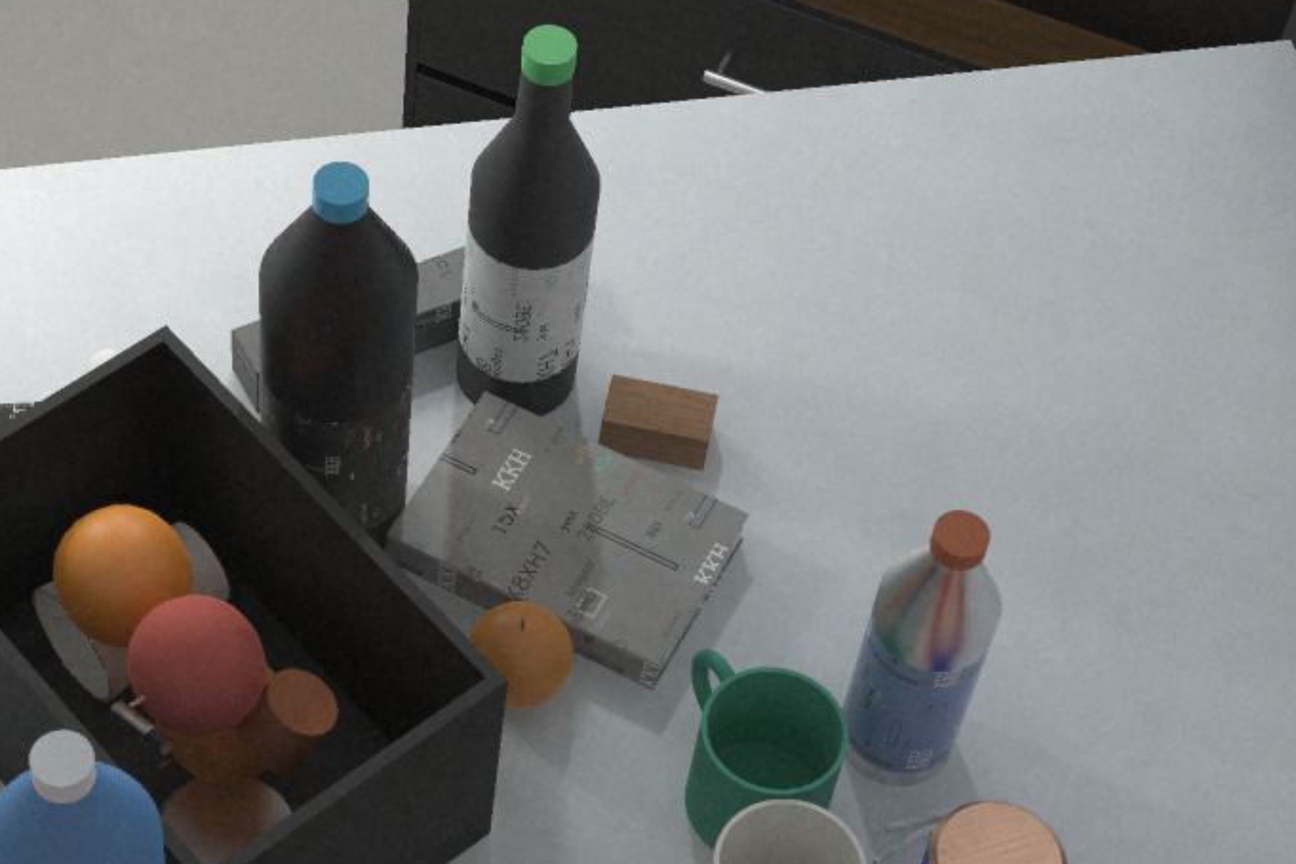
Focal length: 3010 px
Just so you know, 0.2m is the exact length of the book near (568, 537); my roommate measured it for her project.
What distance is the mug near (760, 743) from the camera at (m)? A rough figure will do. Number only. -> 1.9
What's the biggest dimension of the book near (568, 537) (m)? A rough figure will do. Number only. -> 0.2
